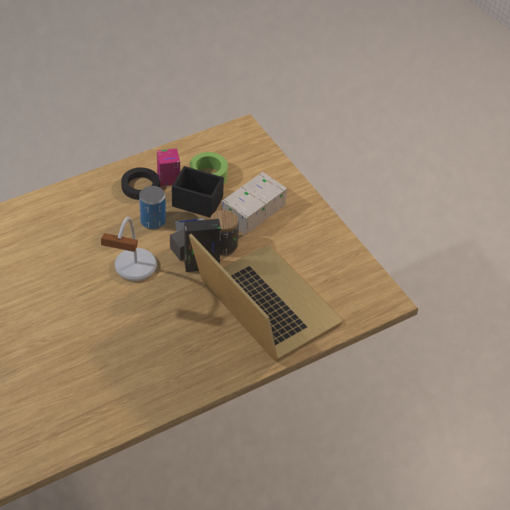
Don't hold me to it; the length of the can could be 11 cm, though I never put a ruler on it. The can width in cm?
7
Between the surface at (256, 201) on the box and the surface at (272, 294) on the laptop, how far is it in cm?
31
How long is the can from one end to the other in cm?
12
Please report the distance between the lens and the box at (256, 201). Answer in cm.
329
